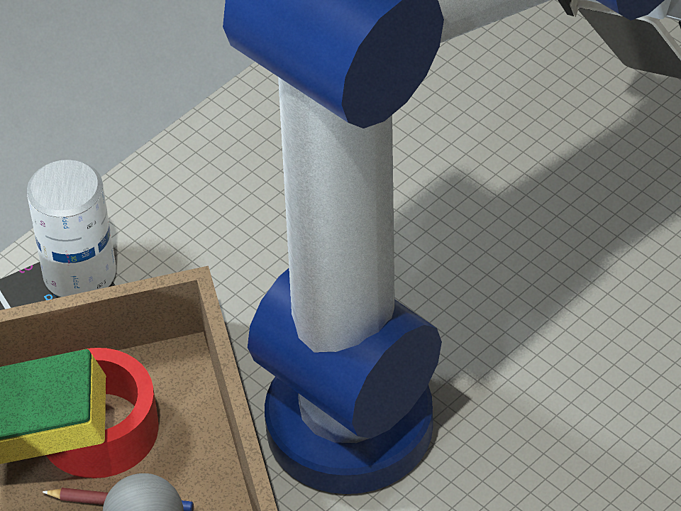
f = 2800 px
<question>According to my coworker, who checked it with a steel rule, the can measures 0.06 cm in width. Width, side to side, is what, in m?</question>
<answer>Roughly 0.06 metres. The 0.06 cm figure must have the wrong number or unit.</answer>
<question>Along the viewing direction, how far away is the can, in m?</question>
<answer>roughly 2.41 metres</answer>
